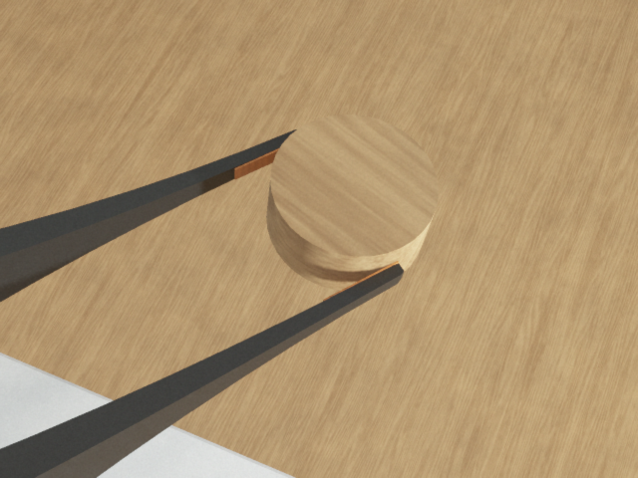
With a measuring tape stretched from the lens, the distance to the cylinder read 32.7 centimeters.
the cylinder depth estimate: 32.7 centimeters.
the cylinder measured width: 5.5 centimeters.
